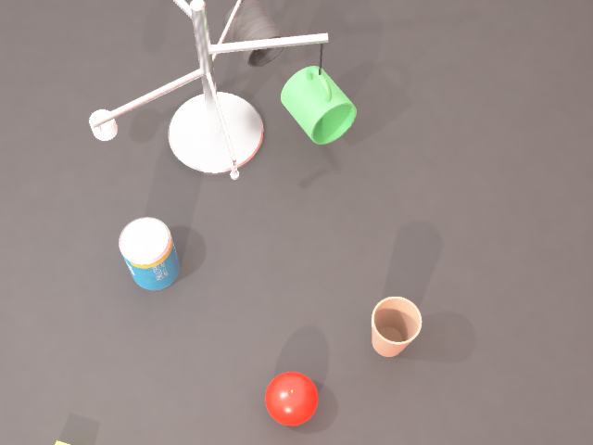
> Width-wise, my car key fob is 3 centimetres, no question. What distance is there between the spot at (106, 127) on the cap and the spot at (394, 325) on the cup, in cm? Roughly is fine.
51 centimetres
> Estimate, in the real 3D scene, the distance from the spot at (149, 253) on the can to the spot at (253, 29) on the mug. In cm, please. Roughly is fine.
38 centimetres
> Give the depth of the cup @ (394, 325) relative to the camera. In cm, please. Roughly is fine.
115 centimetres
